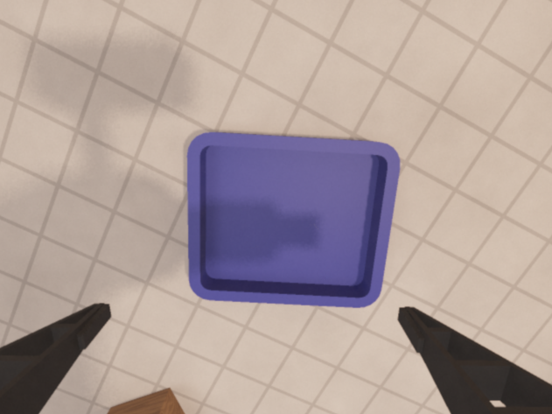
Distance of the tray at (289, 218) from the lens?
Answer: 21.4 cm
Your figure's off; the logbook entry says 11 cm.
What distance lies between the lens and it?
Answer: 11 cm
